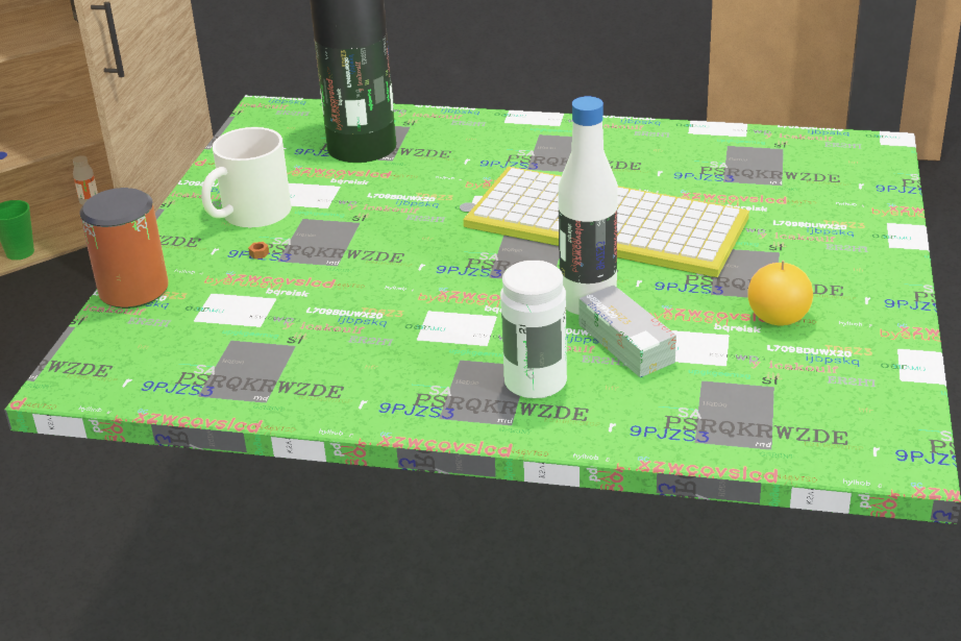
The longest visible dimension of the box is 11 cm.
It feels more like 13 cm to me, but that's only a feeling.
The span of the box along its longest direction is 11 cm.
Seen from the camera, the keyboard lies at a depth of 156 cm.
